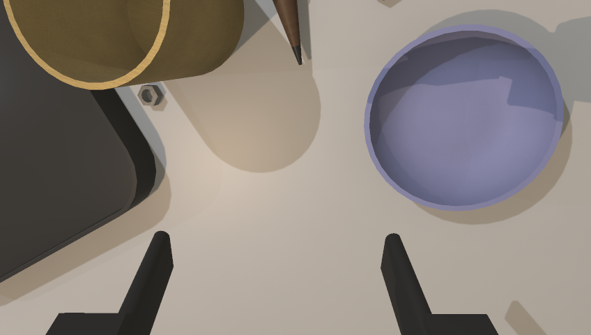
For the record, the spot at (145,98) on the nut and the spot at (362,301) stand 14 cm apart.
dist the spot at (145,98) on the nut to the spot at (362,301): 14 cm
